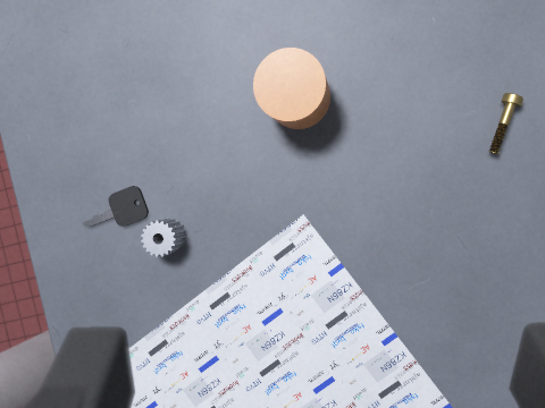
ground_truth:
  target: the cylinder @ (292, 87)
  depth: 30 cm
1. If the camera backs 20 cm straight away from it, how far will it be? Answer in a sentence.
Going by the figure you gave, it's 50 cm.
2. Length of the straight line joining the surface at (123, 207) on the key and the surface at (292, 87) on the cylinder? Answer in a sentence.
Measured in 3D, the distance from the surface at (123, 207) on the key to the surface at (292, 87) on the cylinder is 14.5 cm.
